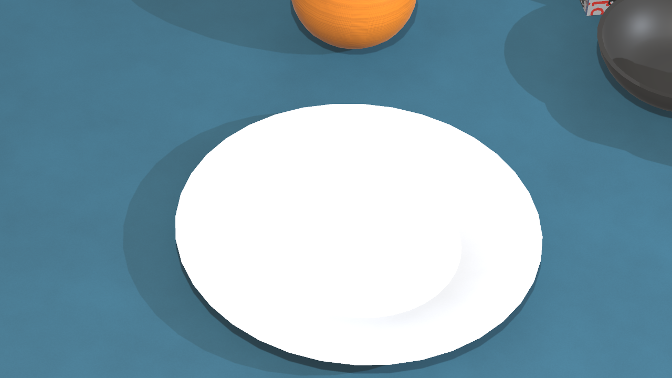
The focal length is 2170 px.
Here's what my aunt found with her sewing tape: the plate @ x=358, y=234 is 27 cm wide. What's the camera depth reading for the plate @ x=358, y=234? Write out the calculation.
True span ~ 27.0 cm (your figure)
Edge pixels: (175, 234), (542, 234)
Apparent span = 542 - 175 = 367 px
Depth = focal length * true span / apparent span = 2170 * 27.0 / 367 = 159.6 cm
